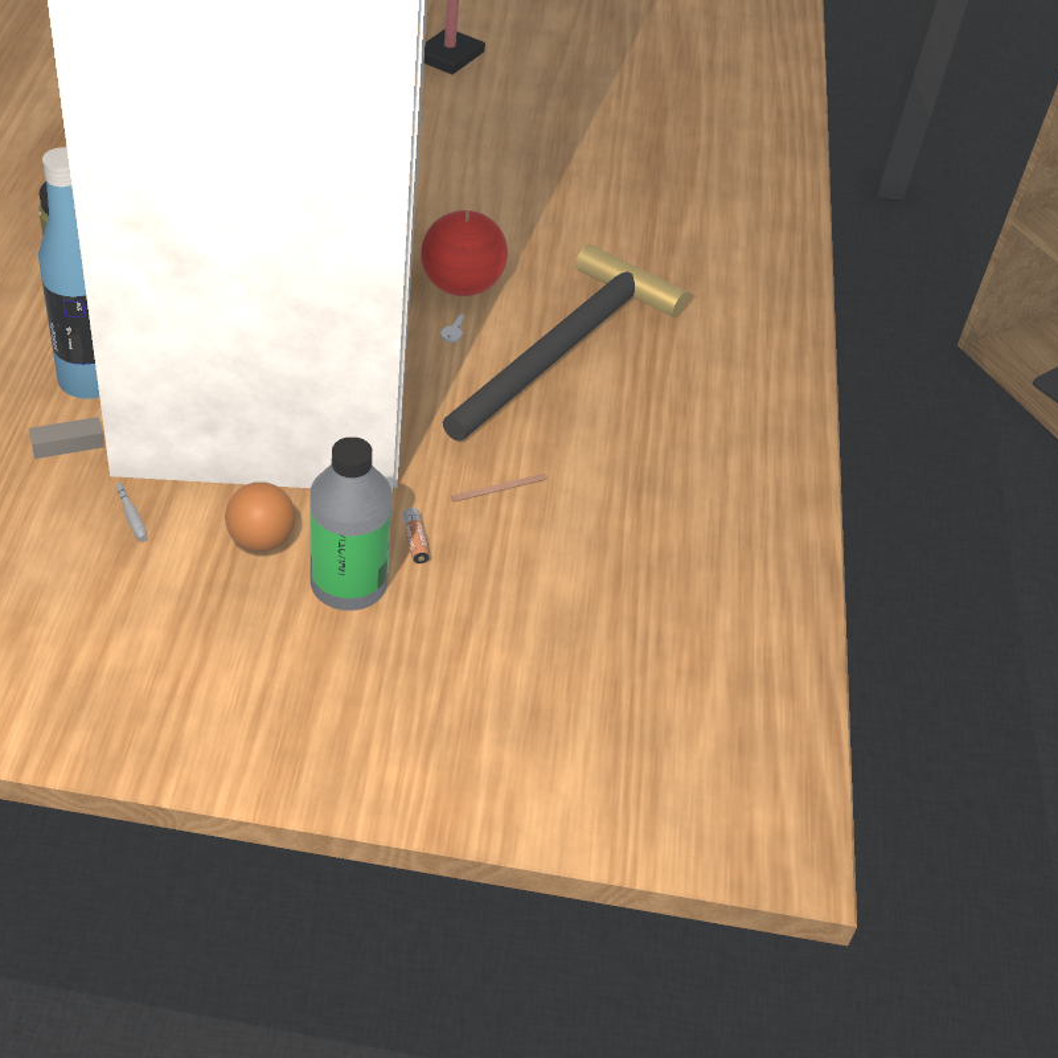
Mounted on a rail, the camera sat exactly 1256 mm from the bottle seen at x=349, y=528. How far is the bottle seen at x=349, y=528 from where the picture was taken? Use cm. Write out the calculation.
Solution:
Distance from the camera = 125.6 cm (given)
So the depth is 125.6 cm.
